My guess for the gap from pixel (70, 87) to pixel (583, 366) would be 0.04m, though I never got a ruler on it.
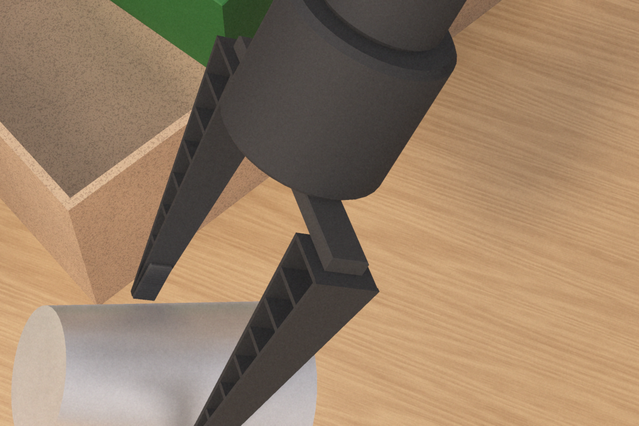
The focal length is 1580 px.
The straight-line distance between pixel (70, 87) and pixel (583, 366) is 0.35m.
